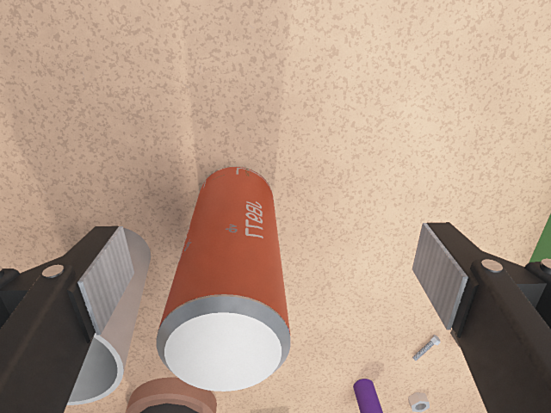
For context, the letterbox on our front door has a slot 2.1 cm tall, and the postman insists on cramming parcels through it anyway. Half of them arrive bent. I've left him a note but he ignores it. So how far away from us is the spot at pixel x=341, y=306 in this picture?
30.9 cm.
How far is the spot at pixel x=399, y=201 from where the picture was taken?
26.1 cm.
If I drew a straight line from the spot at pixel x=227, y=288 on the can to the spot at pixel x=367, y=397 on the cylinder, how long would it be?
28.8 cm.
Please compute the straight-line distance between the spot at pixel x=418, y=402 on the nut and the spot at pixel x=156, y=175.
35.6 cm.
